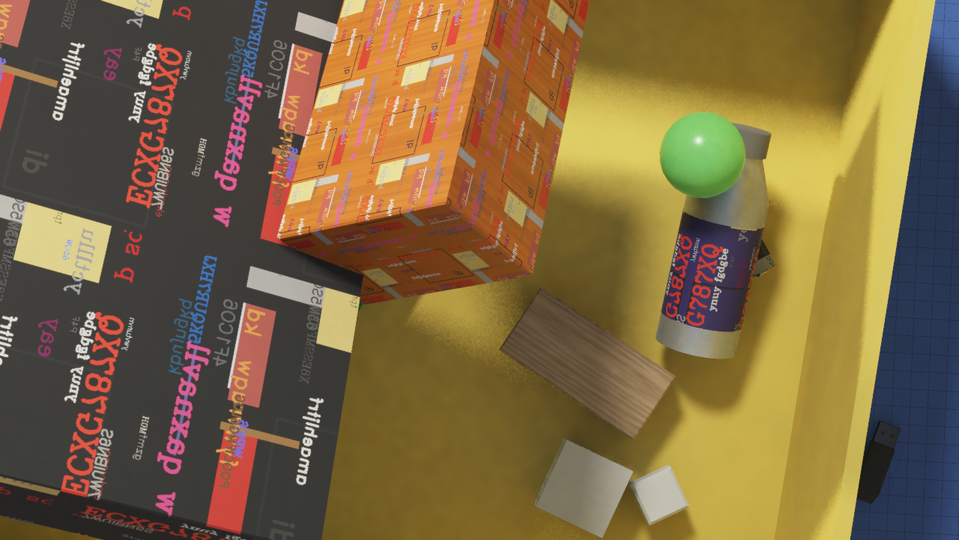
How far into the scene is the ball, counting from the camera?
964 mm
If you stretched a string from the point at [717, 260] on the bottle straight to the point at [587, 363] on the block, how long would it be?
89 mm
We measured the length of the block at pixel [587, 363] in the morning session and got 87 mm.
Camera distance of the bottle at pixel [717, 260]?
1019 mm
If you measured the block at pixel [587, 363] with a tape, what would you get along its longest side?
87 mm
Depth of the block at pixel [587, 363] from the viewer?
1043 mm
